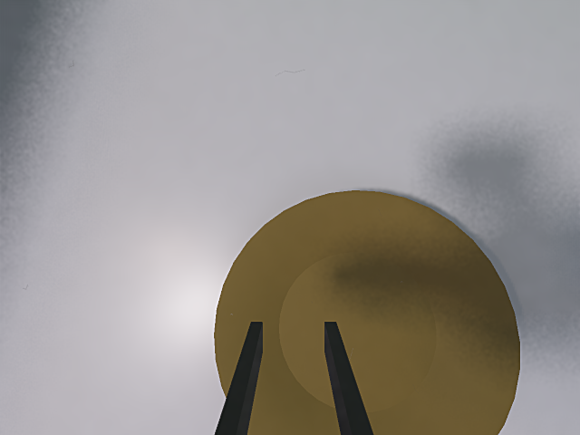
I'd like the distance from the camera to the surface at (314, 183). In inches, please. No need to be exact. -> 7 inches
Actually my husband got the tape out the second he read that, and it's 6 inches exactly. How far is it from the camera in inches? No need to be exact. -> 6 inches
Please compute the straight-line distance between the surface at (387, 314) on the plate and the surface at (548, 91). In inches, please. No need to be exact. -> 6 inches
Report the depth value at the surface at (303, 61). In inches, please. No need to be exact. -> 6 inches
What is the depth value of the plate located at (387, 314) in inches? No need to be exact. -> 5 inches
